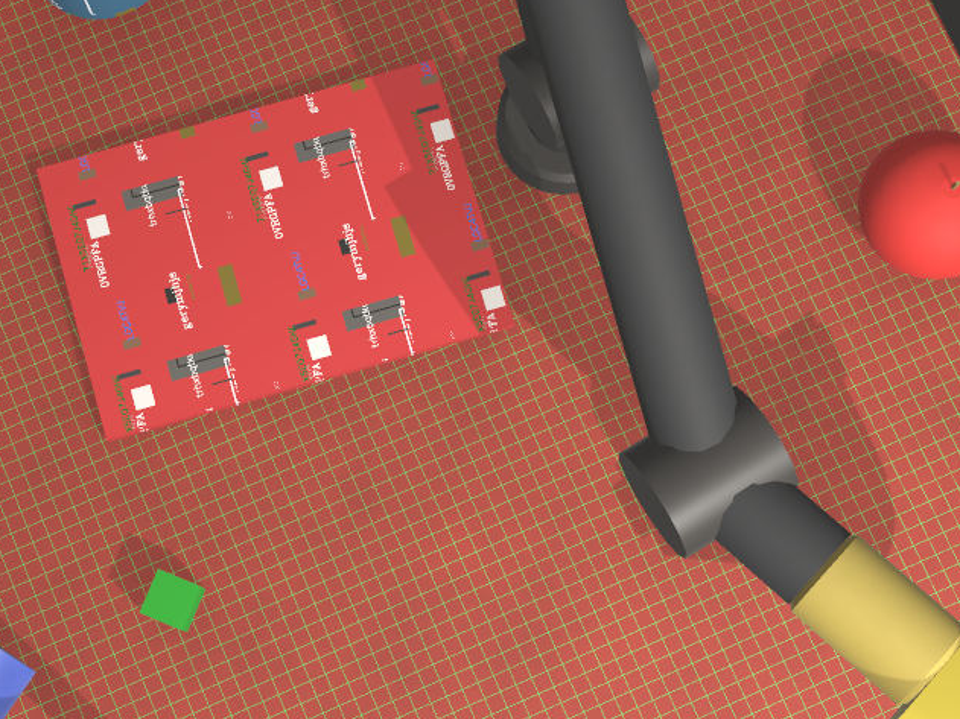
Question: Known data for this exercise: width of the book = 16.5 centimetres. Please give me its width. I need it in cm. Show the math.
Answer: Actual size: about 16.5 cm (given)
Answer: 16.5 cm
